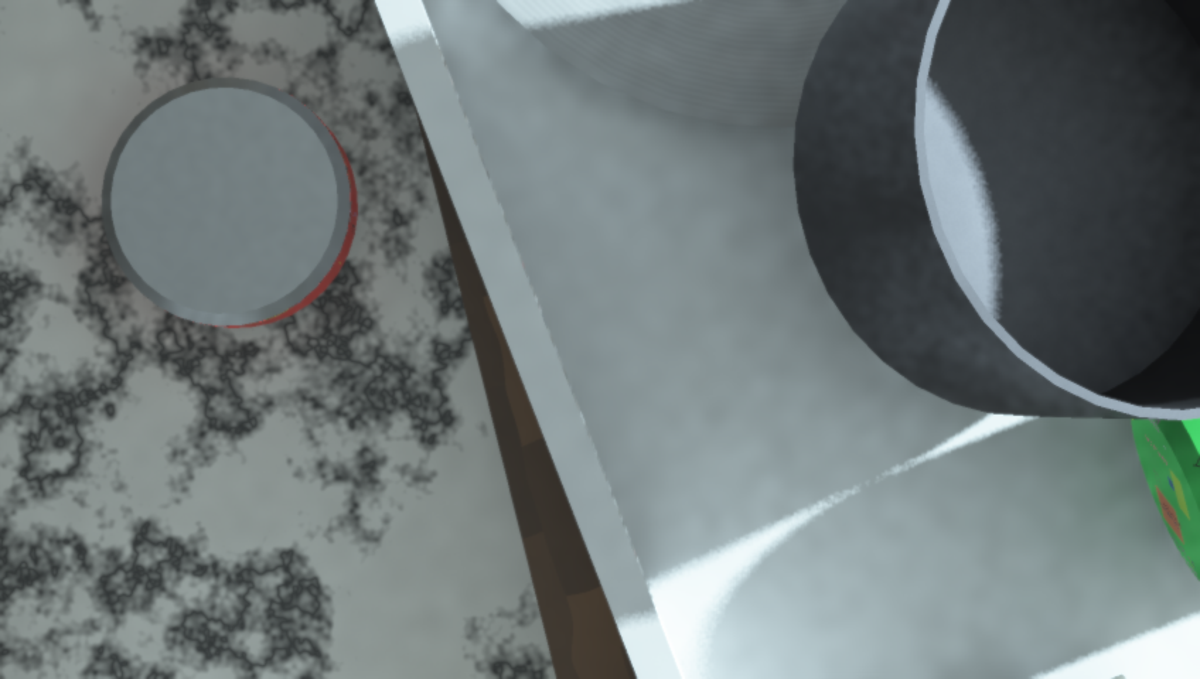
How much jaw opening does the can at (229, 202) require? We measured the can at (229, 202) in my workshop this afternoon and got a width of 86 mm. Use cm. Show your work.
True span ≈ 8.6 cm (your figure)
No estimate is needed, so the answer is 8.6 cm.
